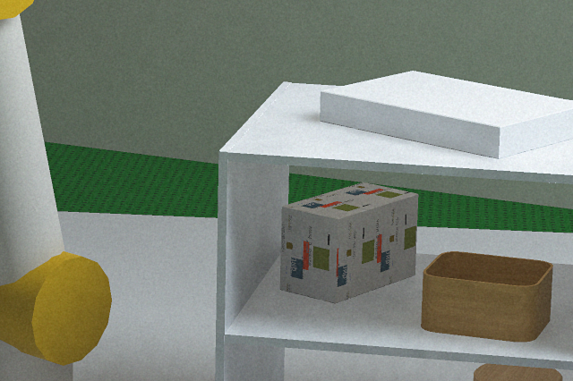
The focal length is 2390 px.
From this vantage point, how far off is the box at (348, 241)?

2.08m.

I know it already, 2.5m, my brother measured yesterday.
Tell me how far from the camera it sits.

2.5m.

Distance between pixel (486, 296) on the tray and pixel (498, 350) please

0.06m.

